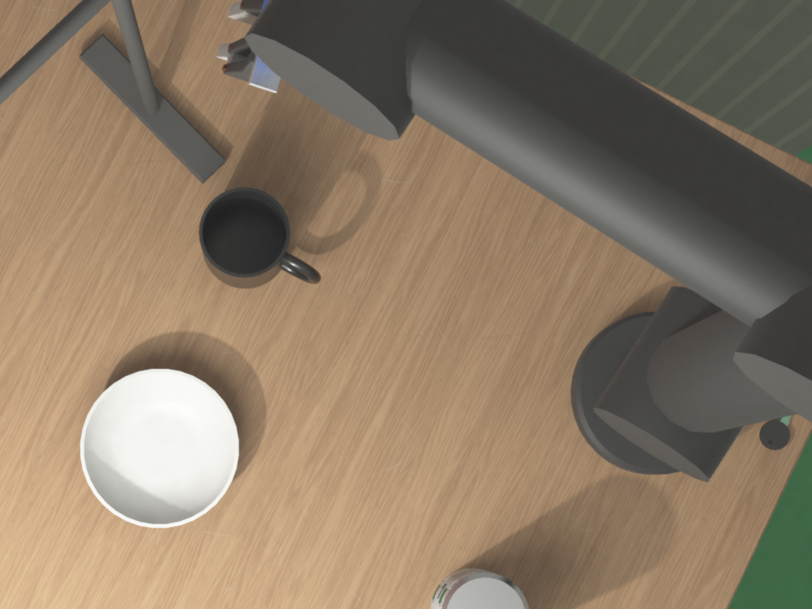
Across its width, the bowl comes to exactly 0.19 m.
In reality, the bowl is 0.19 m wide.
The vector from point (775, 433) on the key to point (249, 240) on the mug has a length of 0.69 m.
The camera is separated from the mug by 2.48 m.
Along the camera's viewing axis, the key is 2.46 m out.
